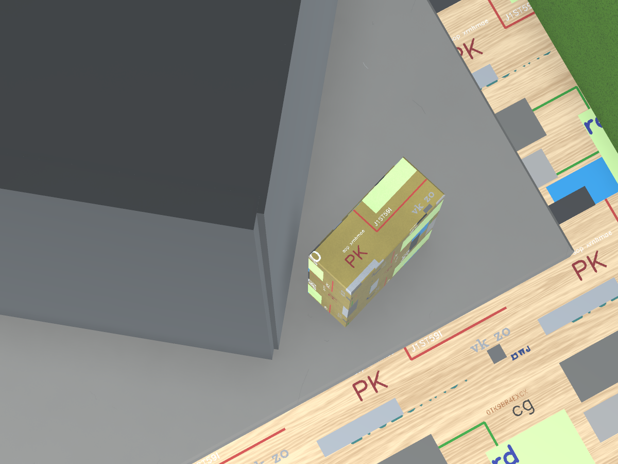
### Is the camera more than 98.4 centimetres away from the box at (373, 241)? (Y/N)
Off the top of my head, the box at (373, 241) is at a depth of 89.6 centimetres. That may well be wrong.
Y

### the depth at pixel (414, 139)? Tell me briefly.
143.8 centimetres, roughly.

